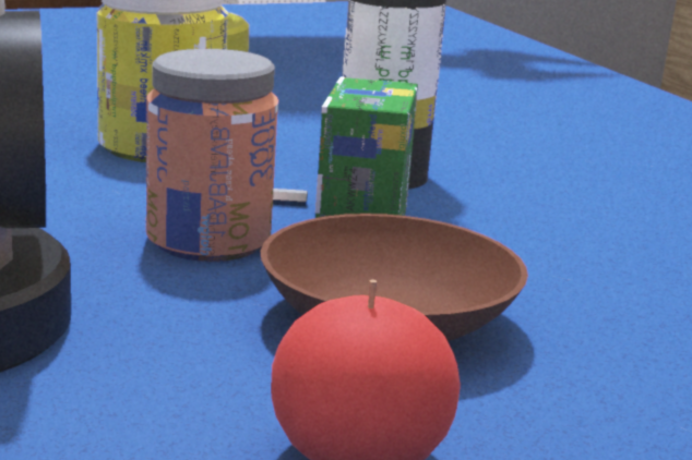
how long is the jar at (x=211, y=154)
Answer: around 11.2 cm
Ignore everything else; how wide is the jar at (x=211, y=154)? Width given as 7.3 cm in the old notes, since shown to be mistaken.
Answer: It measures about 6.7 cm.
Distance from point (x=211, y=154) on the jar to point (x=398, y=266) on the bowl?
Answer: About 11.1 cm.
